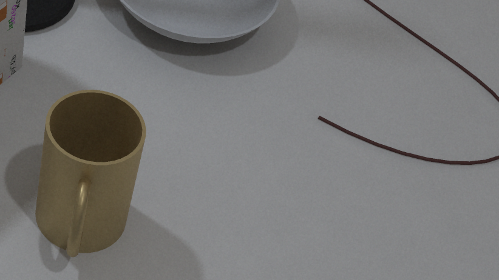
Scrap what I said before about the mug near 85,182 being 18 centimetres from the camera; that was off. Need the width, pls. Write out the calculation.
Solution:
Distance ≈ 82.6 cm
Endpoints: (40, 168), (135, 179)
Span in the image = sqrt((135 - 40)^2 + (179 - 168)^2) = 96 px
Focal length ≈ 1060 px
True span = distance * span in the image / focal length = 82.6 * 96 / 1060 = 7.5 cm
